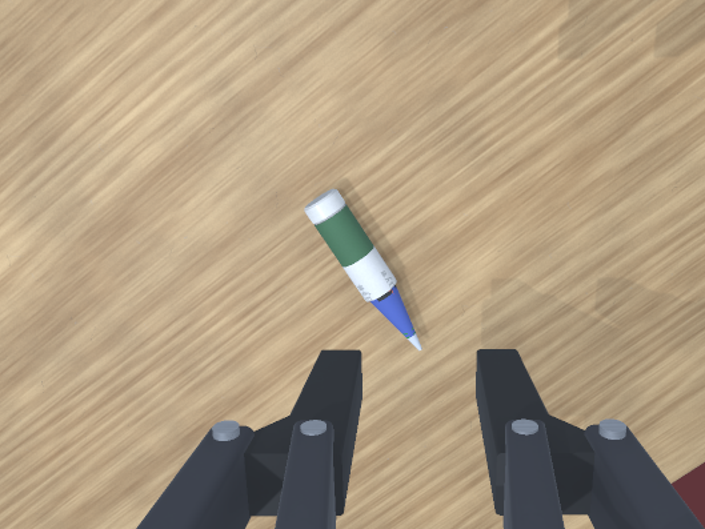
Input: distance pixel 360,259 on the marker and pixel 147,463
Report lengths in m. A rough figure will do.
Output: 0.16 m
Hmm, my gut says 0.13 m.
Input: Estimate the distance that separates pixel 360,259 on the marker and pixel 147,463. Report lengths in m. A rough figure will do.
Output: 0.16 m
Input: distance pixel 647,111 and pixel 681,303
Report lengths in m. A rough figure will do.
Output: 0.1 m
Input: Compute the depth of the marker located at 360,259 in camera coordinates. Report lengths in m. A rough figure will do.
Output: 0.33 m
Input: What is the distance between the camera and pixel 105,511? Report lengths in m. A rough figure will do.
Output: 0.4 m
